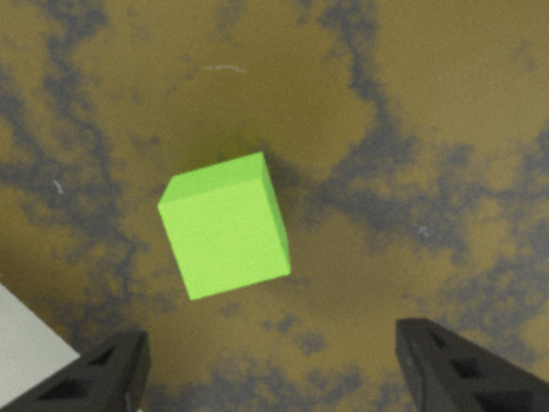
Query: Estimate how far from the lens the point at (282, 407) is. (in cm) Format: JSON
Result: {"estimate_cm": 20.9}
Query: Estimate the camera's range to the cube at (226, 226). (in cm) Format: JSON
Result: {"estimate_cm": 15.8}
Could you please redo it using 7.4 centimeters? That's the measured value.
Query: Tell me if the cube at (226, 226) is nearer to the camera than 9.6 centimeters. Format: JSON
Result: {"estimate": true}
